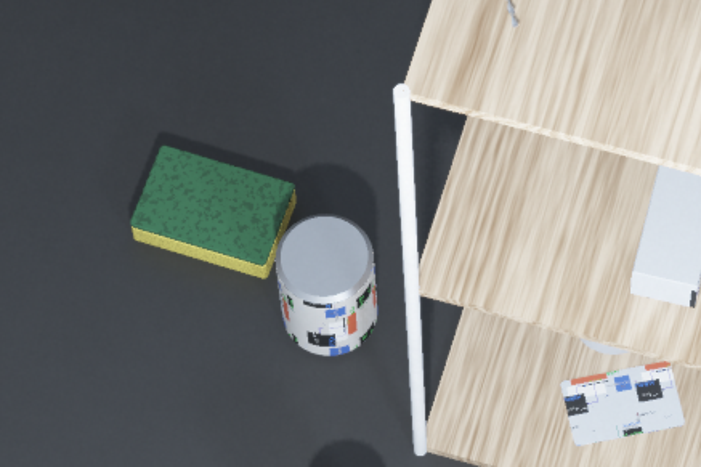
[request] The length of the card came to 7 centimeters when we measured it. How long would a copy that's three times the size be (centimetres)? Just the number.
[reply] 21
